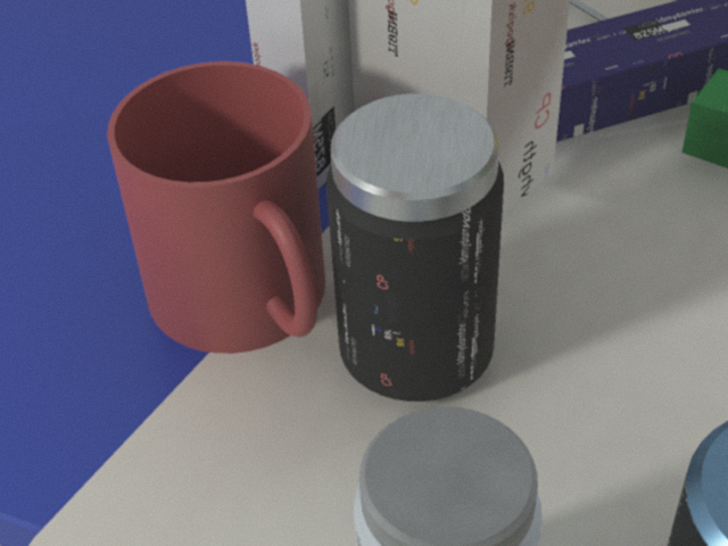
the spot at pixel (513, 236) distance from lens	61cm
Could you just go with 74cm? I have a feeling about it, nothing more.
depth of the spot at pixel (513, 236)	61cm
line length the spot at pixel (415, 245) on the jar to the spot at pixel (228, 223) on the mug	9cm
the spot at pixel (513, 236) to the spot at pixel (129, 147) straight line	20cm
